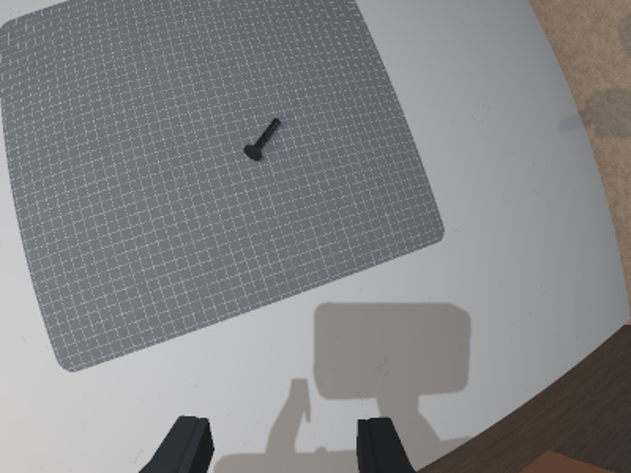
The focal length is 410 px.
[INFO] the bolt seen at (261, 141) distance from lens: 15 inches
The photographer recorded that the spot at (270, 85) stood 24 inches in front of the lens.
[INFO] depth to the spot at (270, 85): 24 inches
